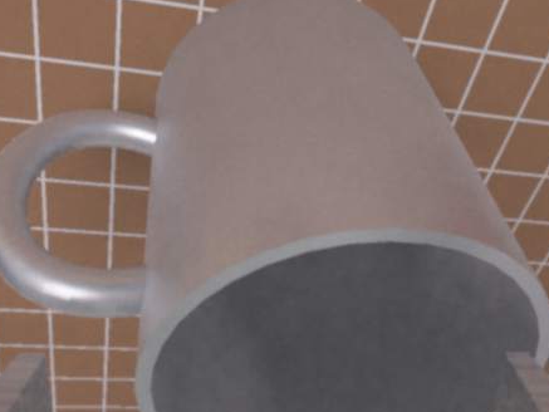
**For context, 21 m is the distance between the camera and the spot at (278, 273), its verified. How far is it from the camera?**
That 21 m doesn't fit this picture. I'd estimate 20.9 centimetres.

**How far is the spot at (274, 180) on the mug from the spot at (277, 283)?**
~9.3 centimetres

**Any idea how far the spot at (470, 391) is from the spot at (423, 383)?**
~1.5 centimetres

